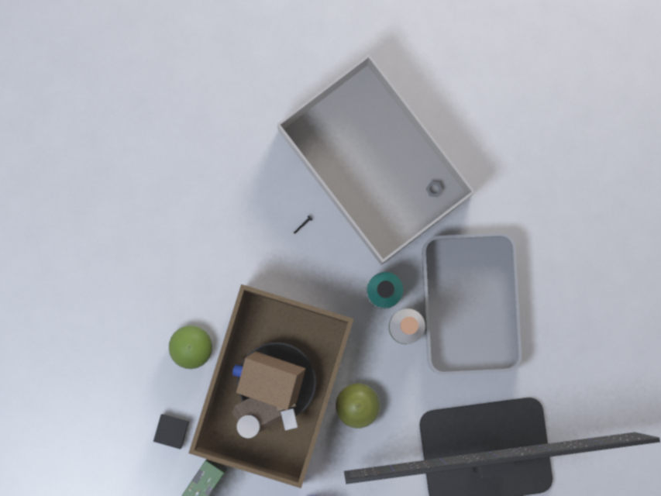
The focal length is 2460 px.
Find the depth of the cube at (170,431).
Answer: 4.3 m.
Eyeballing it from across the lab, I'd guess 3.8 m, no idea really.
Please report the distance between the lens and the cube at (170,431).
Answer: 4.3 m.
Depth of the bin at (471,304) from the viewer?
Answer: 4.3 m.
